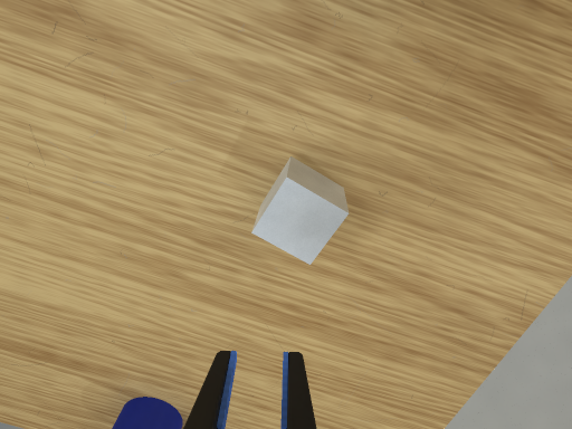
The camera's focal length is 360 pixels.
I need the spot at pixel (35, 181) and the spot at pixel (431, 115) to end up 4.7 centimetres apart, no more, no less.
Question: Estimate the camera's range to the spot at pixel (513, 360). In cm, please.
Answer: 151.6 centimetres

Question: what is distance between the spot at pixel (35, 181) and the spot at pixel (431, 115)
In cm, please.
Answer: 27.3 centimetres

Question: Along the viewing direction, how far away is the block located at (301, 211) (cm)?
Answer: 20.9 centimetres

